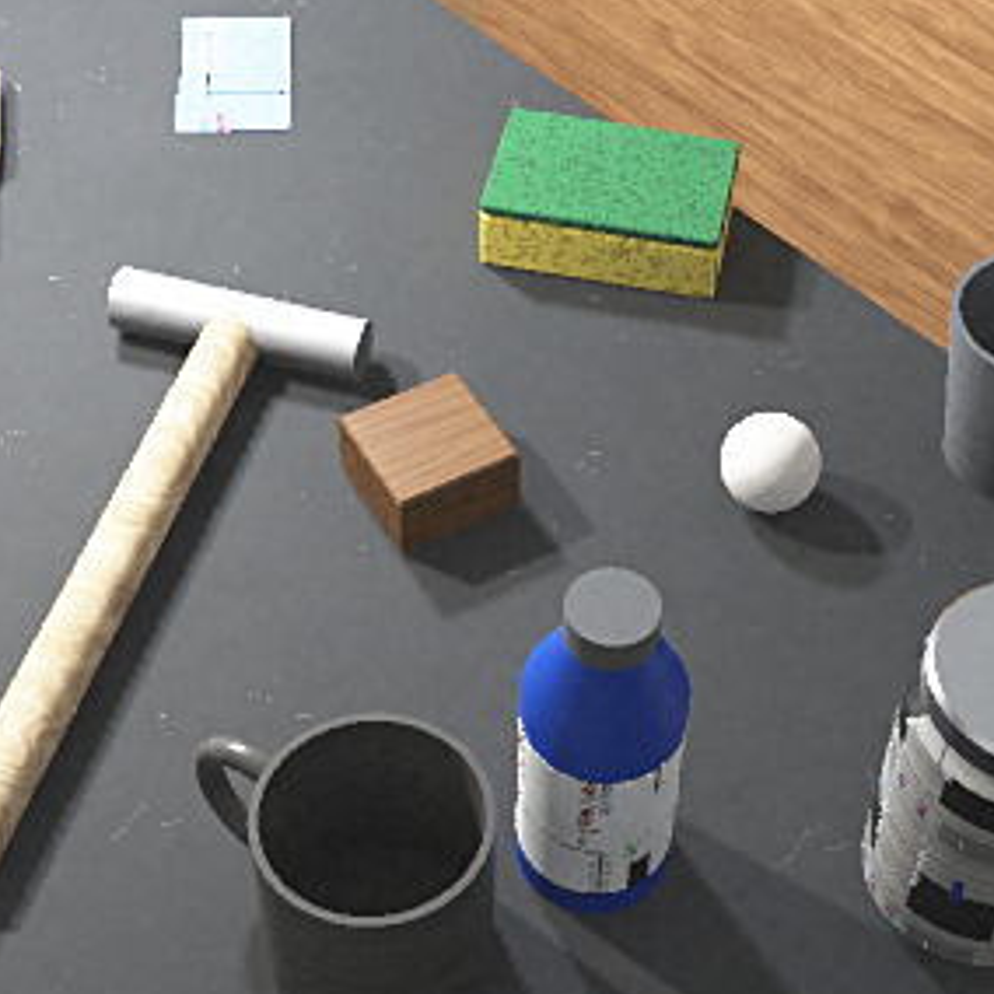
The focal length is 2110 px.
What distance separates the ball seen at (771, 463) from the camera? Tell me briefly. Roughly 823 millimetres from the viewpoint.
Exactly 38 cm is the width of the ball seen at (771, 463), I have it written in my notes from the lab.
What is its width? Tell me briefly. About 38 millimetres, going by the photo. Is 38 cm a typo?
